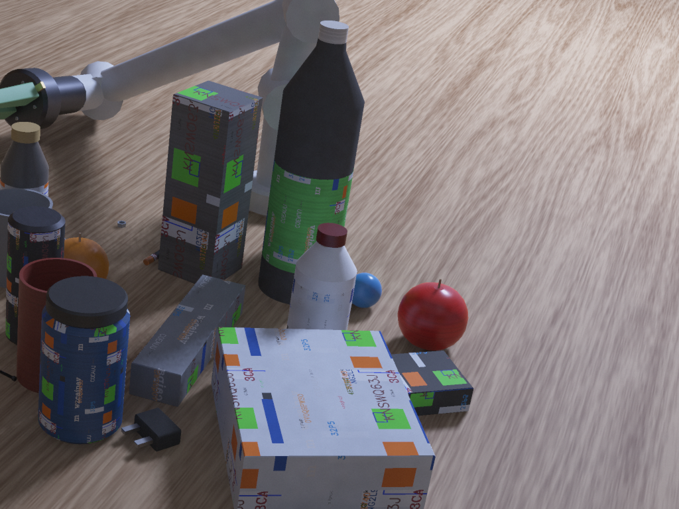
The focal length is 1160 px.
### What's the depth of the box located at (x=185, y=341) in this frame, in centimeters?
113.1

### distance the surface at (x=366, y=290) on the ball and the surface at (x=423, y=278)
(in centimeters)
13.4

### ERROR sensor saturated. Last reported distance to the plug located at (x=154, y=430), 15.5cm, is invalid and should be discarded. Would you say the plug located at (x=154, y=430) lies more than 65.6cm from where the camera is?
Yes.

